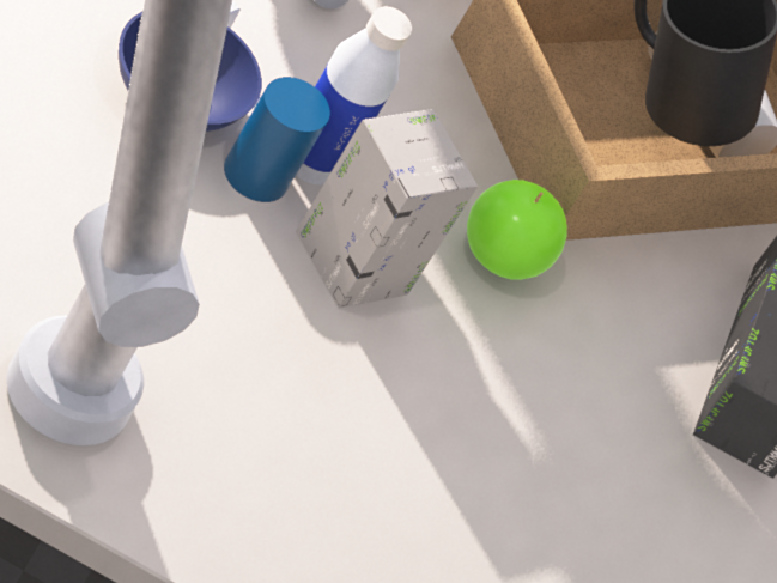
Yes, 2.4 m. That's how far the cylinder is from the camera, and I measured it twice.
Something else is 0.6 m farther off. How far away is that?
3 m
